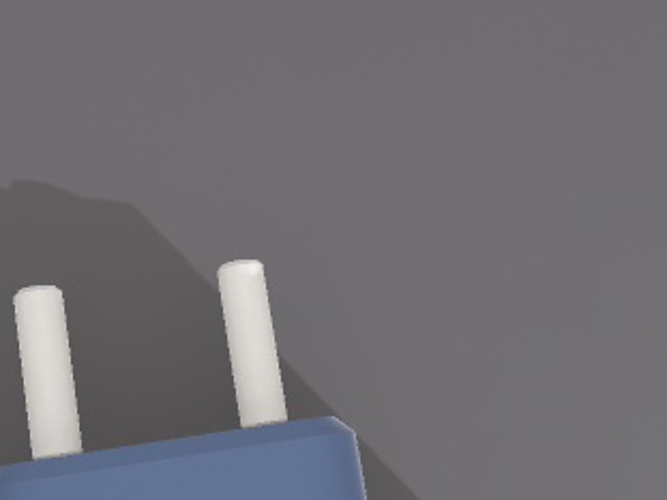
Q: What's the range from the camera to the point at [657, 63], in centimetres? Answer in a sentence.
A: I'd estimate 14.3 centimeters.
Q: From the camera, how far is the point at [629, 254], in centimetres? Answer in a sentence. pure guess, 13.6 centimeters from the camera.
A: I'd estimate 13.7 centimeters.
